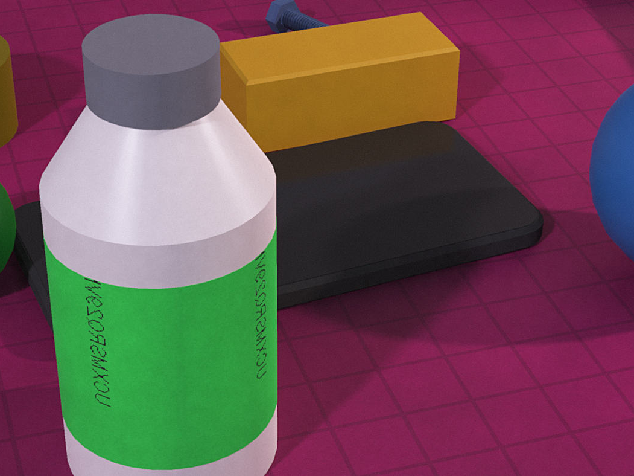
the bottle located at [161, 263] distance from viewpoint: 0.332 m
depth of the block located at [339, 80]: 0.514 m
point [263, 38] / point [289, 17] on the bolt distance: 0.065 m
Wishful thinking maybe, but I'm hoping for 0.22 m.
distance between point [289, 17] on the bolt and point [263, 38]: 0.065 m
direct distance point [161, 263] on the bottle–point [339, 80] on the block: 0.196 m
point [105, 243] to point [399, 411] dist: 0.112 m
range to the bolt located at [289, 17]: 0.592 m
